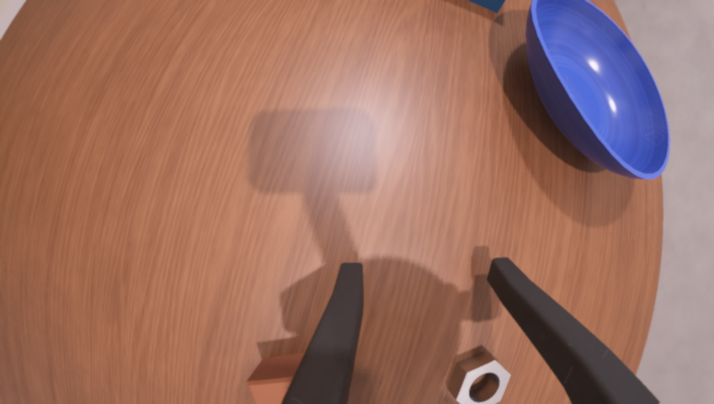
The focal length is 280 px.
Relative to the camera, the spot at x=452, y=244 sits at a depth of 12.5 centimeters.
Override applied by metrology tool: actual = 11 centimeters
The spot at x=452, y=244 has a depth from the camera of 11 centimeters.
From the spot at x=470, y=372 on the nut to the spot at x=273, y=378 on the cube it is 7.4 centimeters.
